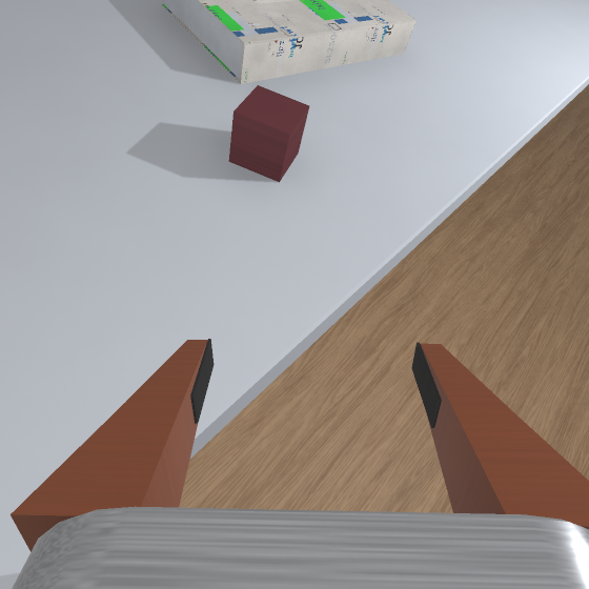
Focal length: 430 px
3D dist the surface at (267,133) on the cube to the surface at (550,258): 143.3 cm
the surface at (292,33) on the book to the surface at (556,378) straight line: 113 cm
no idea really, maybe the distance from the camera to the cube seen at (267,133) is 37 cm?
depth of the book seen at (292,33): 34.9 cm
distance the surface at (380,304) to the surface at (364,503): 50 cm
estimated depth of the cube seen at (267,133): 26.4 cm
